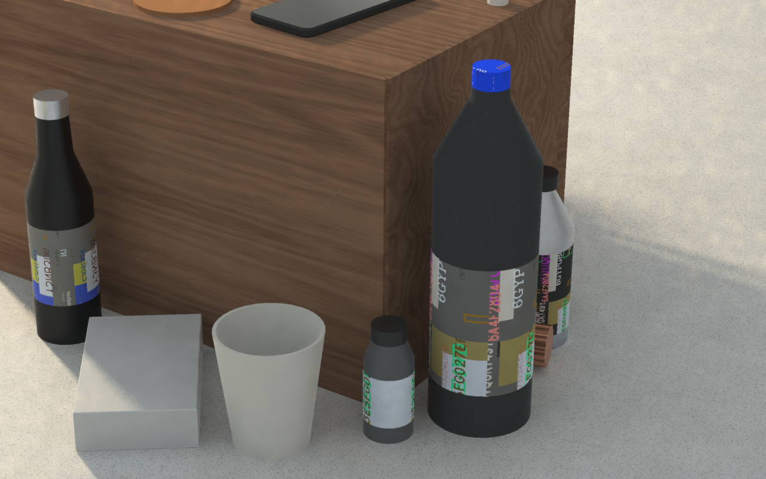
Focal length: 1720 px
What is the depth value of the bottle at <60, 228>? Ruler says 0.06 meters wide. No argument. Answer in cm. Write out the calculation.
Physical size ~ 6.0 cm, as given
Opposite edges: (26, 219), (93, 214)
Apparent size = sqrt((93 - 26)**2 + (219 - 214)**2) = 67 px
Depth = focal length * physical size / apparent size = 1720 * 6.0 / 67 = 154.0 cm
